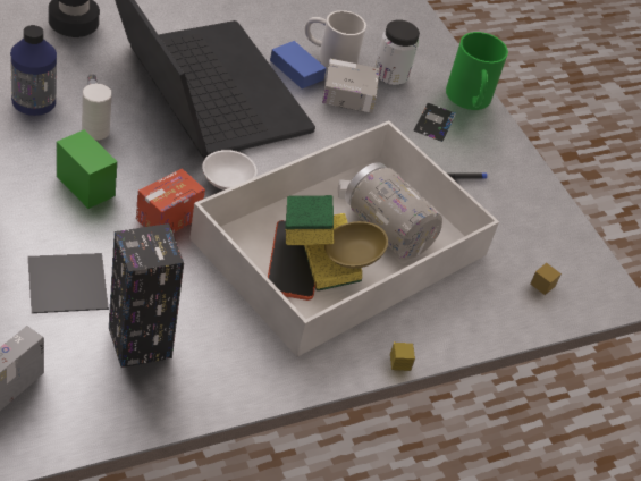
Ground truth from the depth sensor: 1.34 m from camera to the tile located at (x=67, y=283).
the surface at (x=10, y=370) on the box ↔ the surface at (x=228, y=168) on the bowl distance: 0.43 m
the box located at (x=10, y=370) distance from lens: 1.19 m
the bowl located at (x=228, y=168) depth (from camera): 1.51 m
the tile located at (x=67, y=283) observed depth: 1.34 m
